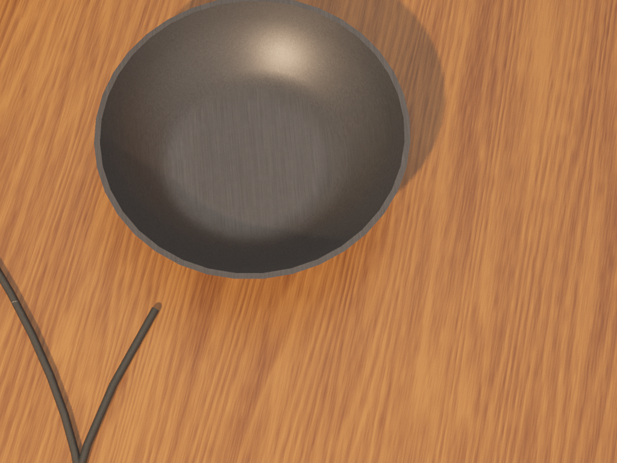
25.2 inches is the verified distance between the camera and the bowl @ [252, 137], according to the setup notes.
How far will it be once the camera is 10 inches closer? 15.2 inches
